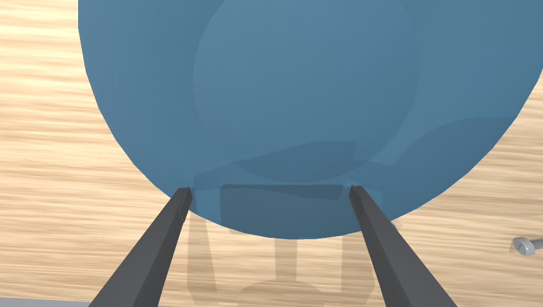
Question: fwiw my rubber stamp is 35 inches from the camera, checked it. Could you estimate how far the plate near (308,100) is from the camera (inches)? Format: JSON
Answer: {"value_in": 5.5}

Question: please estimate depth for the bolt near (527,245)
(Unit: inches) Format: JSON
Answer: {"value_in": 8}

